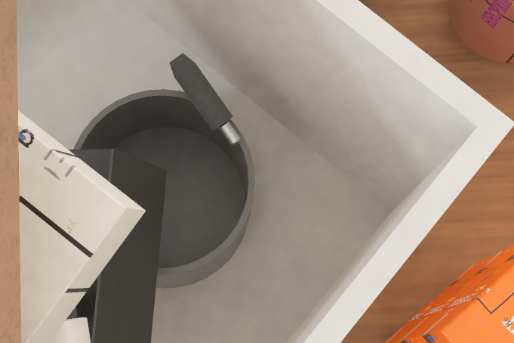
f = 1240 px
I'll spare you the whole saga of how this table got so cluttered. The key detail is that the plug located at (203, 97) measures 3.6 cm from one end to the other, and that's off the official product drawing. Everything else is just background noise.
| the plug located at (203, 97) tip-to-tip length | 3.6 cm. |
